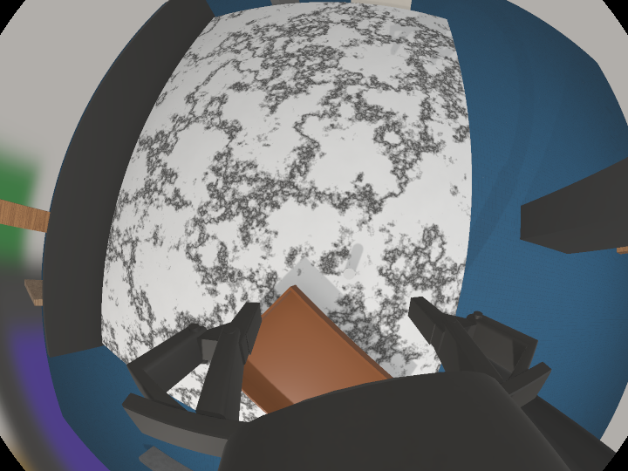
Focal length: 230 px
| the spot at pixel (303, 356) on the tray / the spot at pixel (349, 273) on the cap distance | 18 cm |
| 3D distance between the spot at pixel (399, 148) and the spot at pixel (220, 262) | 42.4 cm |
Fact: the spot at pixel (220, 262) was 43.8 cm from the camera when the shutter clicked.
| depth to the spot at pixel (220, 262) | 43.8 cm |
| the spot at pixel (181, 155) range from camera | 49.2 cm |
